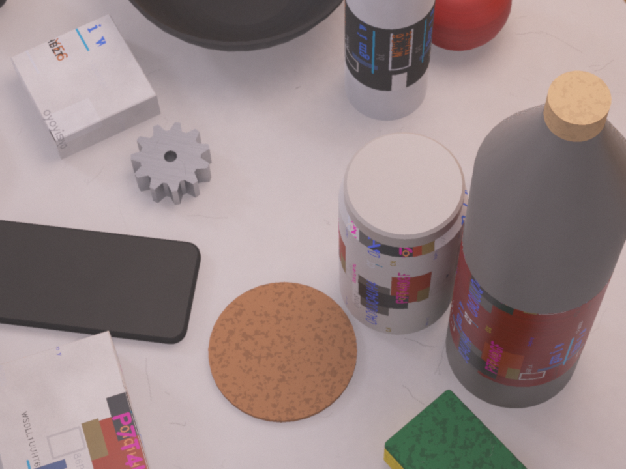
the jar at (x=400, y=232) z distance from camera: 84 centimeters
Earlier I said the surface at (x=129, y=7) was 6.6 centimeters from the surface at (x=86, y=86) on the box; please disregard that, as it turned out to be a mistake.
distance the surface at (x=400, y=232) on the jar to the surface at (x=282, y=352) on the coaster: 16 centimeters
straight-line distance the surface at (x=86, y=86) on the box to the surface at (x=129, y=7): 9.3 centimeters
